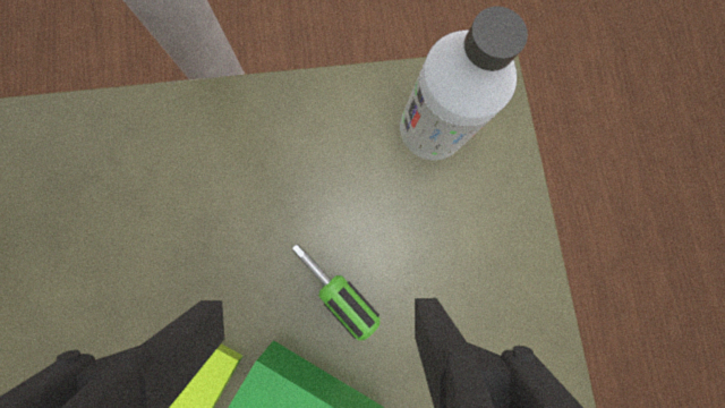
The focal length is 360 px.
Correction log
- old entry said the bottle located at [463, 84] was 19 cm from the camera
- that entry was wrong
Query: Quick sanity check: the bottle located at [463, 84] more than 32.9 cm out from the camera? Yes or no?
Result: no
